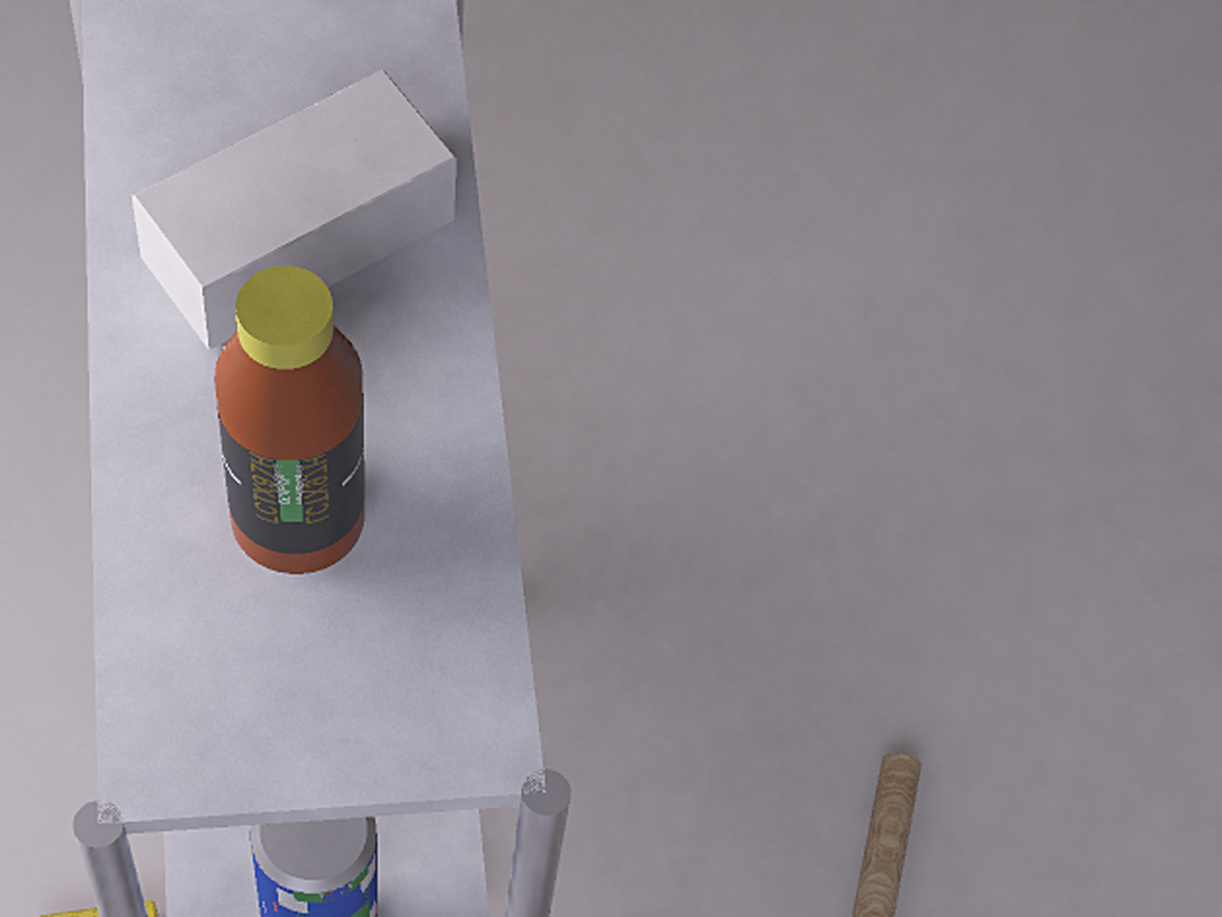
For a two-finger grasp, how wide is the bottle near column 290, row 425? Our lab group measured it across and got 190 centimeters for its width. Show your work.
190 centimeters can't be right, so I'll go by the picture.
Depth ~ 77.7 cm
Endpoints: (218, 419), (362, 419)
Span in the image = 362 - 218 = 144 px
Focal length ~ 2400 px
Actual span = depth * span in the image / focal length = 77.7 * 144 / 2400 = 4.7 cm
